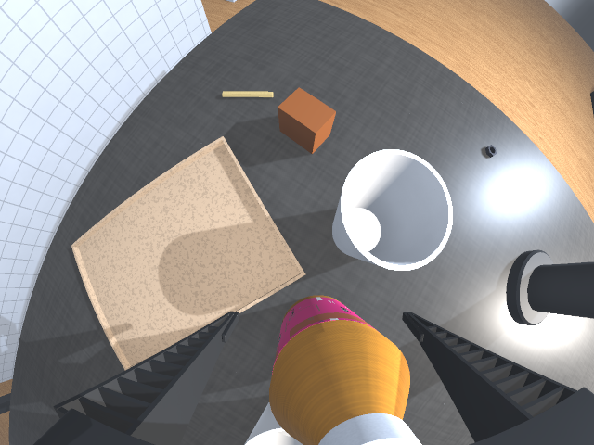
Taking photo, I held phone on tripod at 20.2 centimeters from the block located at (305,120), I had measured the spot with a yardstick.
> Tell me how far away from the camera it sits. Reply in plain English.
It's 20.2 centimeters away.
